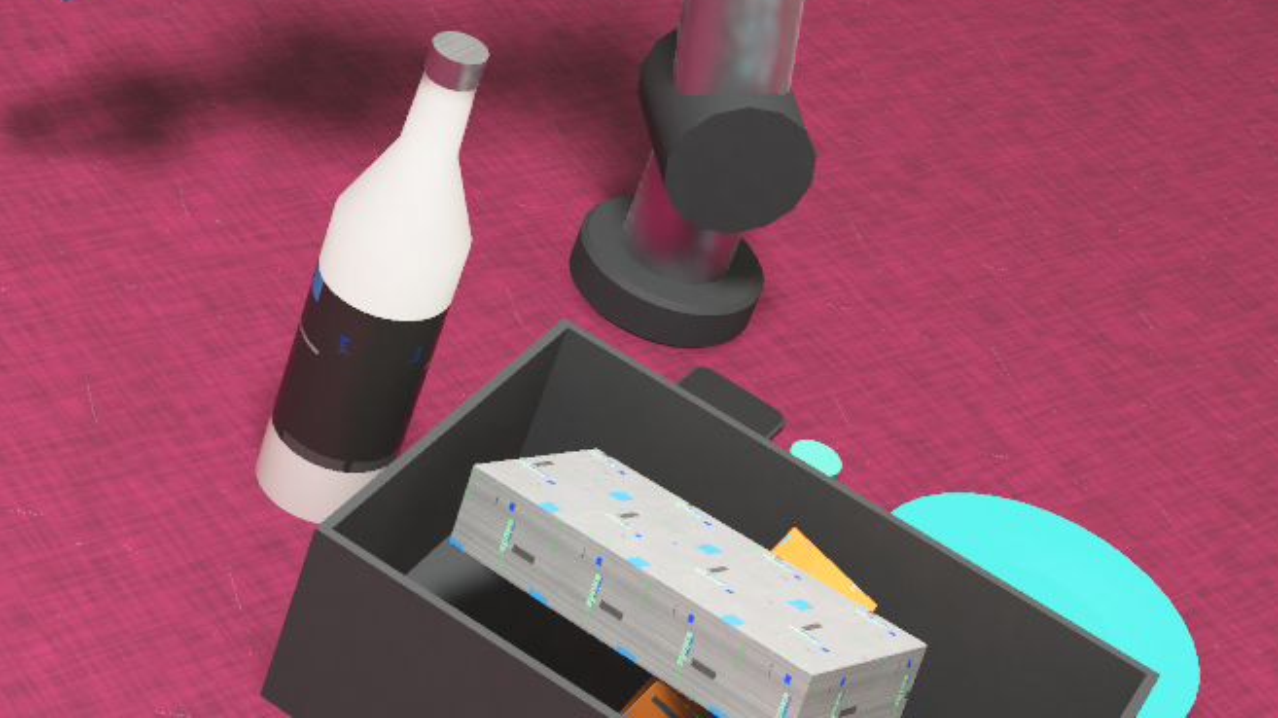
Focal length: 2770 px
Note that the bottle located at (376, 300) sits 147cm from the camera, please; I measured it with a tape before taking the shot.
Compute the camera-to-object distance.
147cm
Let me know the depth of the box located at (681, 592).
136cm
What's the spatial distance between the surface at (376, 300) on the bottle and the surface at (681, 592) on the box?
24cm
